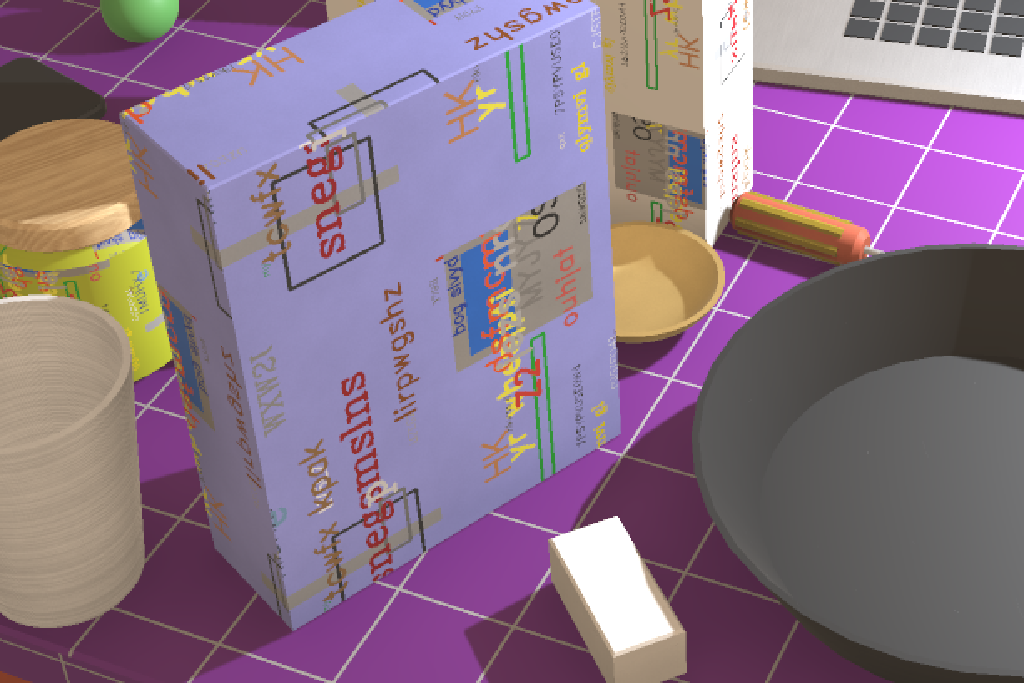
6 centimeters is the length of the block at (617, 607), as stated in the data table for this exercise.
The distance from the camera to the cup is 70 centimeters.
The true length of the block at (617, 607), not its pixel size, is 6 centimeters.
